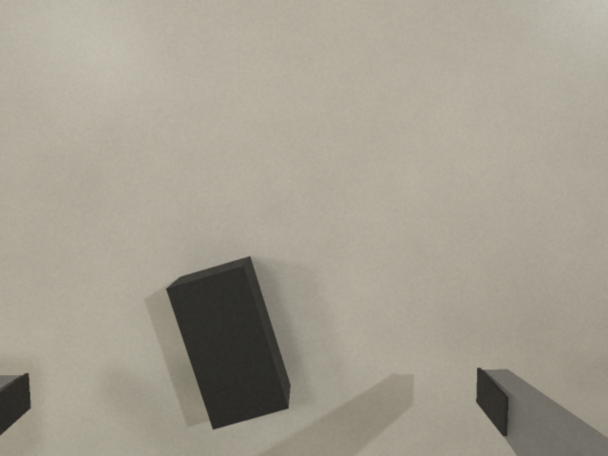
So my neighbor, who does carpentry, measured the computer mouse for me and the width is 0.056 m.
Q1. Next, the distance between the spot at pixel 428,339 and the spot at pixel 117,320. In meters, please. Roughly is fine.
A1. 0.09

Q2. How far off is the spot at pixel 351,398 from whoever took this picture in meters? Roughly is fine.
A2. 0.15

